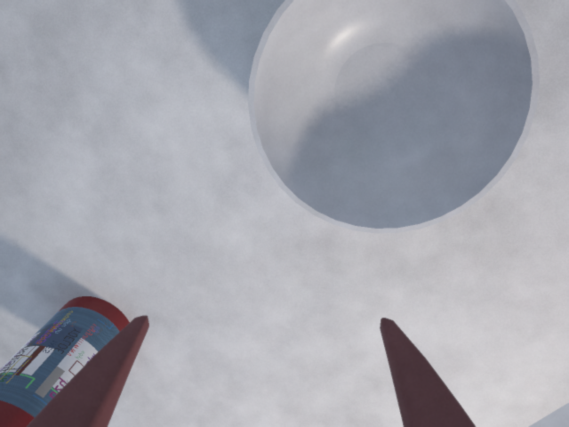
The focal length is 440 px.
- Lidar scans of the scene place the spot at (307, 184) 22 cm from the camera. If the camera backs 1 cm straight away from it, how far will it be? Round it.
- 23 cm
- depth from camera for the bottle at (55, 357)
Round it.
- around 26 cm
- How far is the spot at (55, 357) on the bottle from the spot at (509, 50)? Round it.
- around 29 cm
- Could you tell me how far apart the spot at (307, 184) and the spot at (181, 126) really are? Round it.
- around 8 cm
